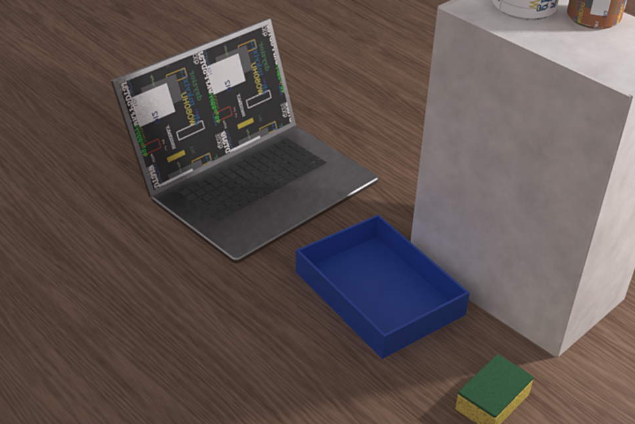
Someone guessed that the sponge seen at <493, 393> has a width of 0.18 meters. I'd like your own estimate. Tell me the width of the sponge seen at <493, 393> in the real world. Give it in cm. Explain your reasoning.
Distance from the camera ≈ 129.1 cm
Opposite edges: (476, 374), (512, 410)
Span in pixels = √((512 − 476)² + (410 − 374)²) = 51 px
Focal length ≈ 910 px
True span = distance from the camera × span in pixels / focal length = 129.1 × 51 / 910 = 7.2 cm
